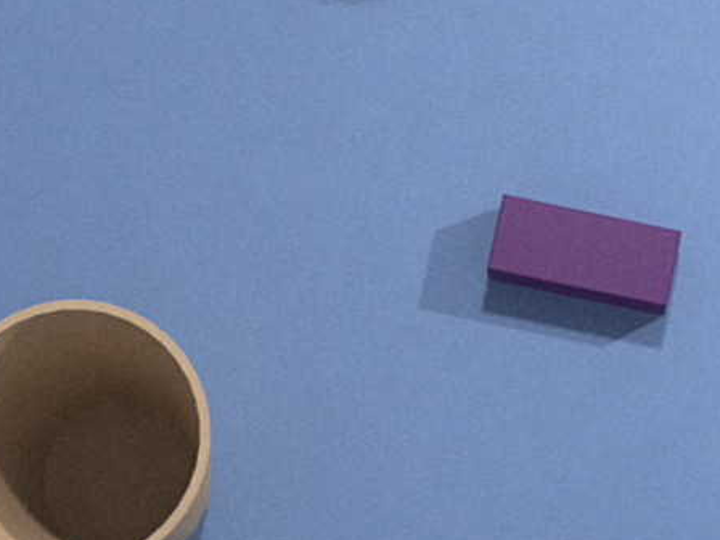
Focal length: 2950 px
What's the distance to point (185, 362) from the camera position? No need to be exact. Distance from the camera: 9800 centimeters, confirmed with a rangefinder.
About 92 centimeters, going by the photo. Is 9800 centimeters a typo?
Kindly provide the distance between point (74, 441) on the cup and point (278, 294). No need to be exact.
9 centimeters
